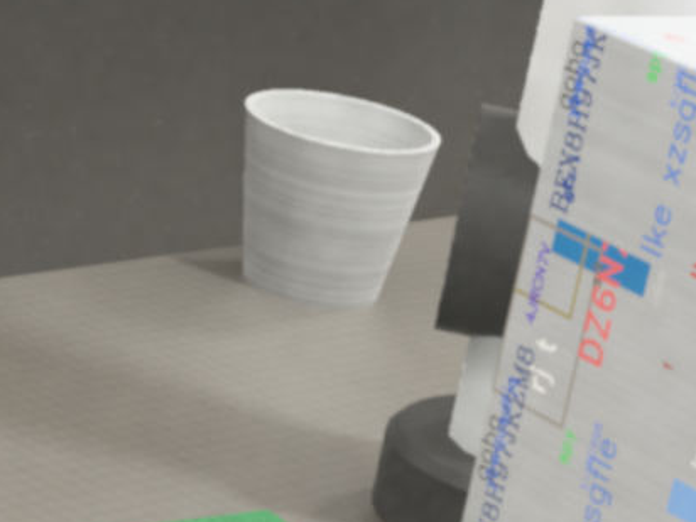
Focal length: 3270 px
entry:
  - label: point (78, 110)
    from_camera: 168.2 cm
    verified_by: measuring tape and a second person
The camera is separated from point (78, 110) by 168.2 cm.
